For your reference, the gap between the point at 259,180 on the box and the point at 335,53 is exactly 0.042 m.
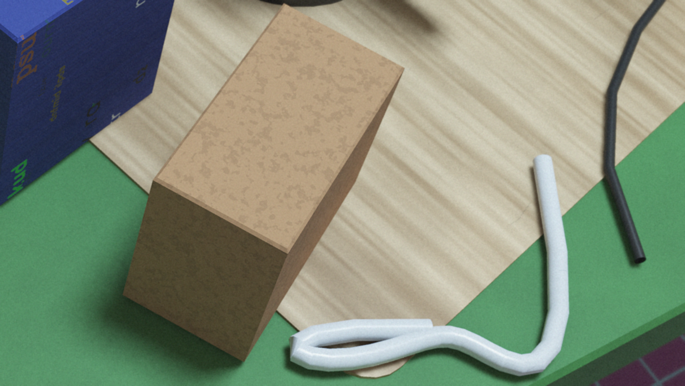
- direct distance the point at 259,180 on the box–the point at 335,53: 0.042 m.
